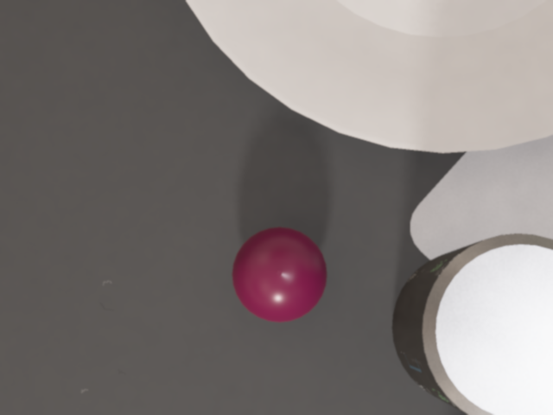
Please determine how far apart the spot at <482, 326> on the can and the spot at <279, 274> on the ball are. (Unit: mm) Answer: 109 millimeters
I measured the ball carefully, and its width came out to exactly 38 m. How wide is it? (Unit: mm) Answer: It looks closer to 38 millimeters, so I'd double-check that 38 m.
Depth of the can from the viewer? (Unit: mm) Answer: 403 millimeters
